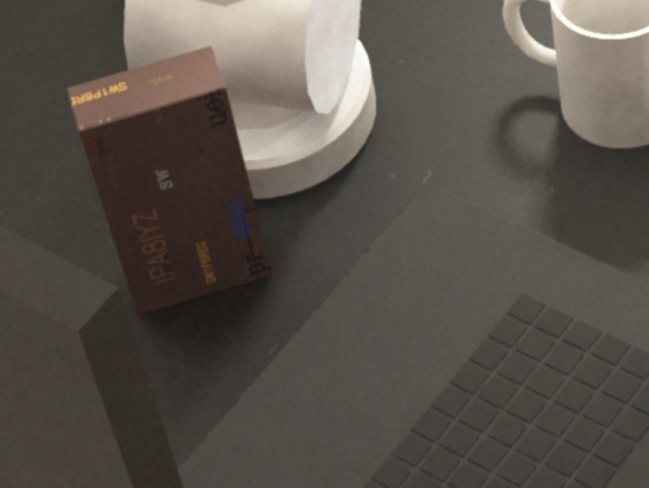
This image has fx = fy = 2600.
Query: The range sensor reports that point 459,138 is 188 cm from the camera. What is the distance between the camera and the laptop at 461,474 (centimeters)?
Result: 168
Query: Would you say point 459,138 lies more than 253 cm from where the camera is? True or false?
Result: false
